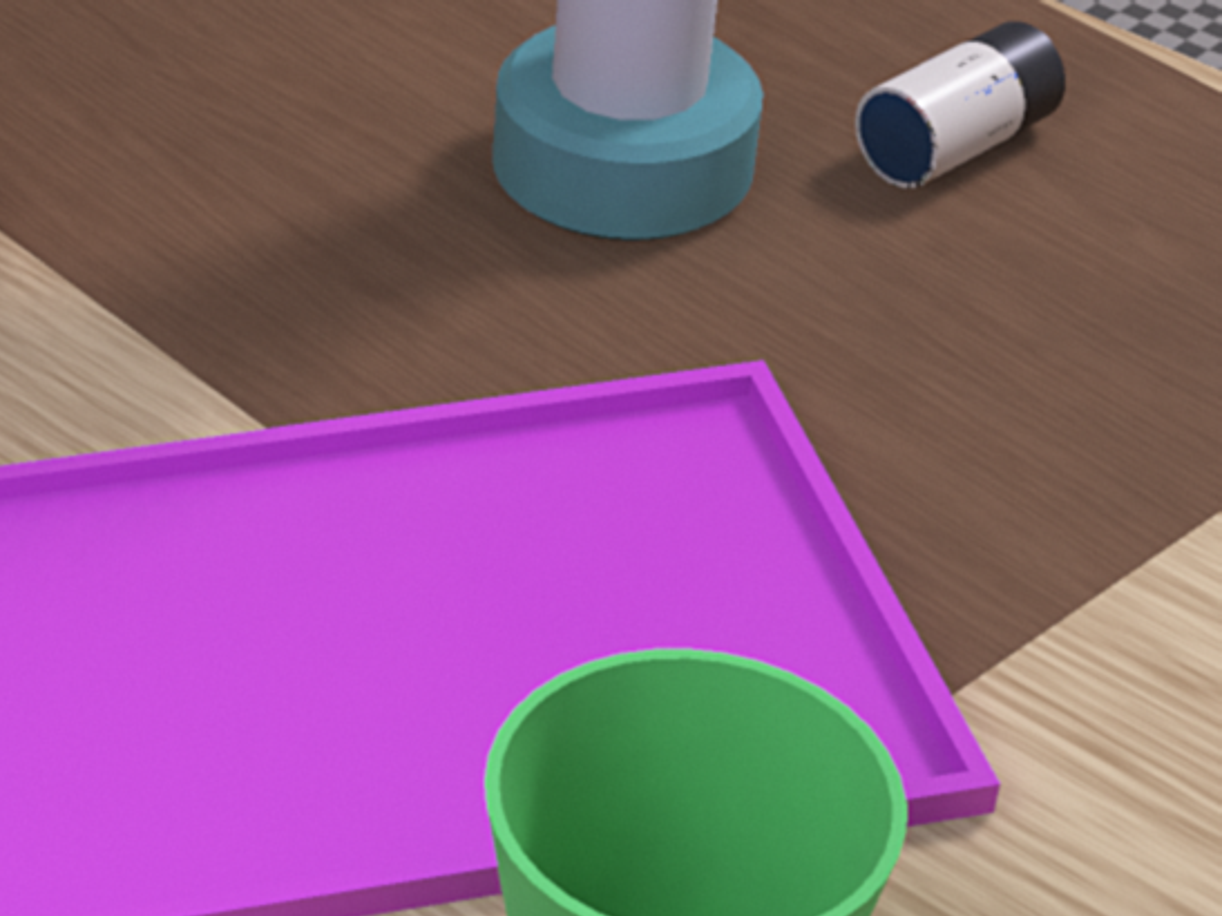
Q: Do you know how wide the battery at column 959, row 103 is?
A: 3.2 centimetres.
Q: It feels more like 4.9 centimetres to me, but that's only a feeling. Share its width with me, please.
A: 3.2 centimetres.
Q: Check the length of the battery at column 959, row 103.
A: 6.8 centimetres.
